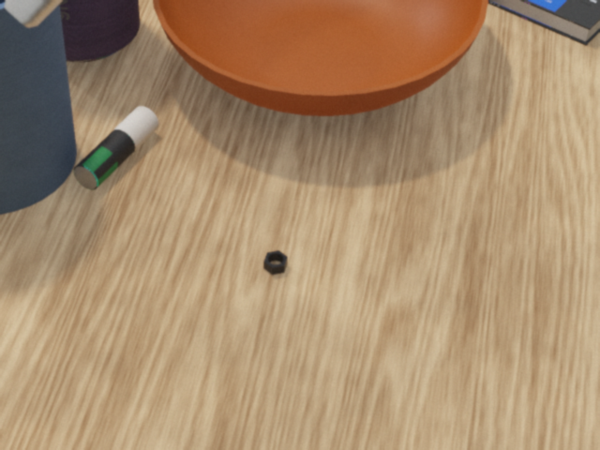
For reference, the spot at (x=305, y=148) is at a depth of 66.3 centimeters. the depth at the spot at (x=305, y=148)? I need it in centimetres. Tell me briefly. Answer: The camera sees the spot at (x=305, y=148) at a depth of 66.3 cm.
